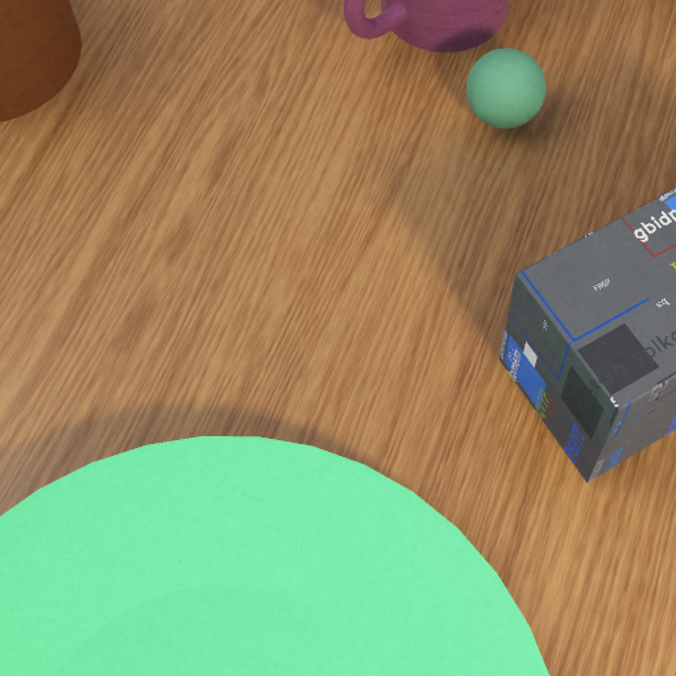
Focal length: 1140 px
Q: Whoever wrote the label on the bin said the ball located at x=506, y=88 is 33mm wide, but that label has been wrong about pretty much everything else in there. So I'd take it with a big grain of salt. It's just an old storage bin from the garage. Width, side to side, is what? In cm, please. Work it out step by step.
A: Distance from the camera ≈ 54.0 cm
Edges: (467, 88), (544, 88)
Span in pixels = 544 - 467 = 77 px
Actual span = distance from the camera · span in pixels / focal length = 54.0 · 77 / 1140 = 3.6 cm
